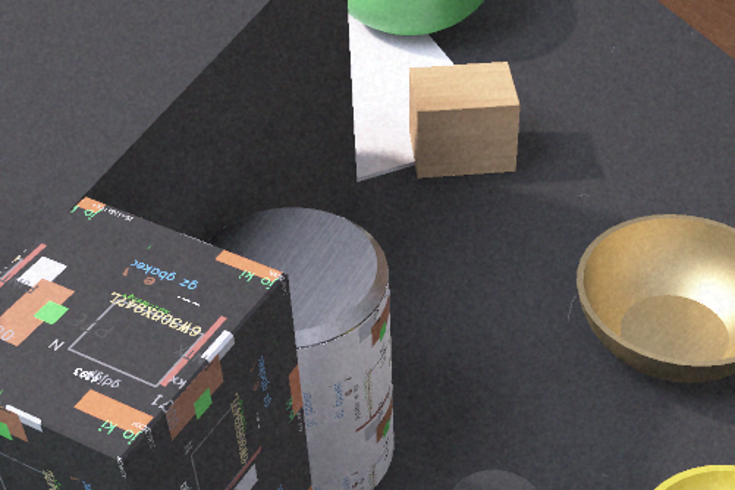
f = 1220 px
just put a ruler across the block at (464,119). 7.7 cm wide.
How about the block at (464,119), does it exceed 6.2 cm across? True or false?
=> true
